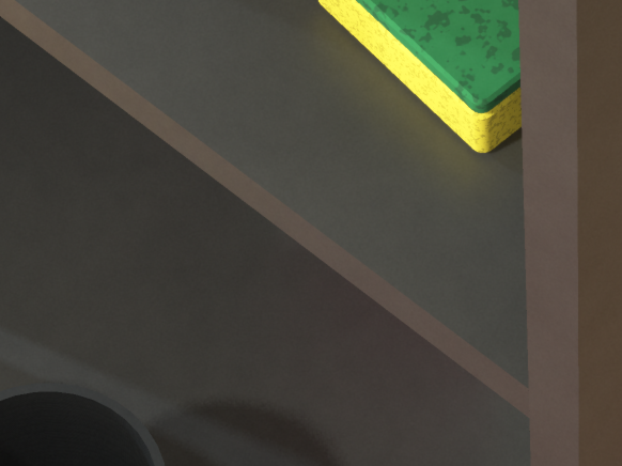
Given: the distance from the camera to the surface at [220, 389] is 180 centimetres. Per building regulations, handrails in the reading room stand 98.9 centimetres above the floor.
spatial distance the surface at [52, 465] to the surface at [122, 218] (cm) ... 15.4
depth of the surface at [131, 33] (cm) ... 143.1
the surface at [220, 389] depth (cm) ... 180
